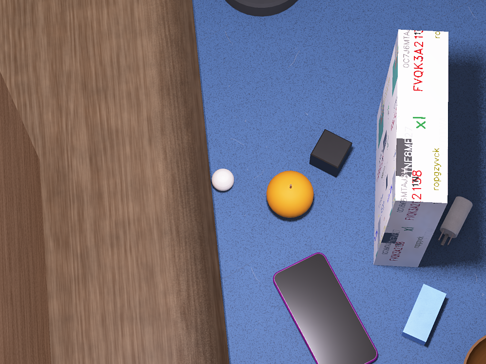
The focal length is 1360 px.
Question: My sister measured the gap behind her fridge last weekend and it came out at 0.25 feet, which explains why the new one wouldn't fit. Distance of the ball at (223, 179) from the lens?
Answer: 5.7 feet

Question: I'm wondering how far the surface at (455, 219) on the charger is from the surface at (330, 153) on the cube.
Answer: 0.6 feet

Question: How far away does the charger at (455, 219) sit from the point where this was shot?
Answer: 5.6 feet

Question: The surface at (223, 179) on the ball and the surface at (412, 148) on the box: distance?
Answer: 1.1 feet

